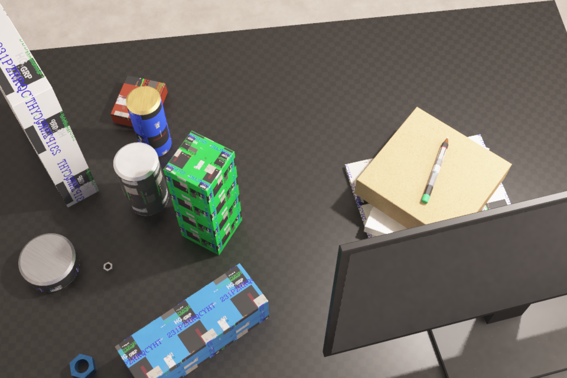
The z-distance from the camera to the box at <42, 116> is 102cm.
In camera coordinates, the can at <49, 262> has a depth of 114cm.
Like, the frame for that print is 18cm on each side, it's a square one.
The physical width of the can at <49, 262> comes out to 8cm.
